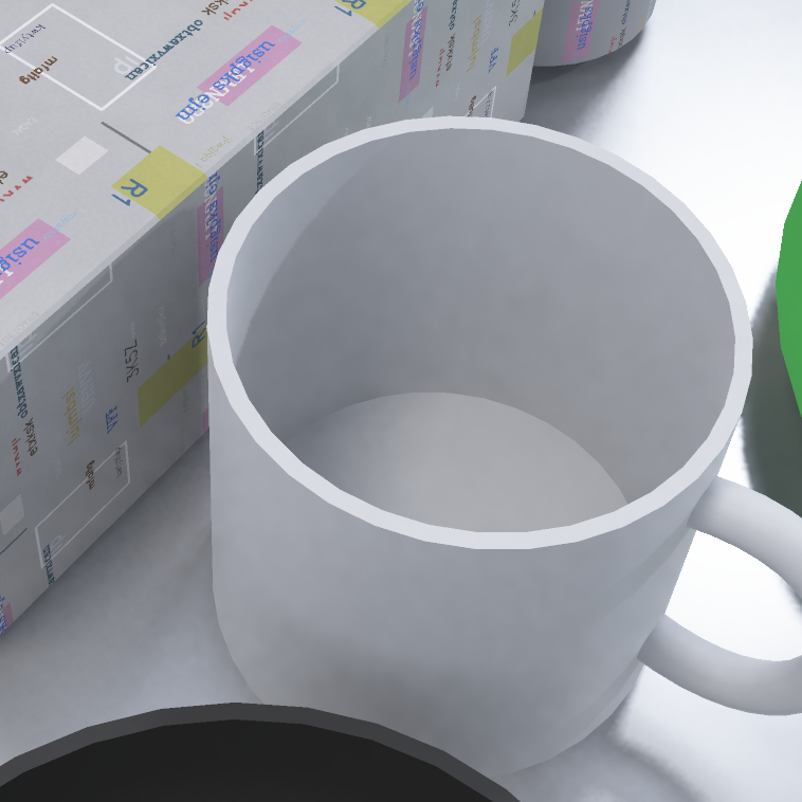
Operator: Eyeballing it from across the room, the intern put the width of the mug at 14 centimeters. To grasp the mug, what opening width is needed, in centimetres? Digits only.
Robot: 9.5
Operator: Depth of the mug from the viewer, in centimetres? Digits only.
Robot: 39.2
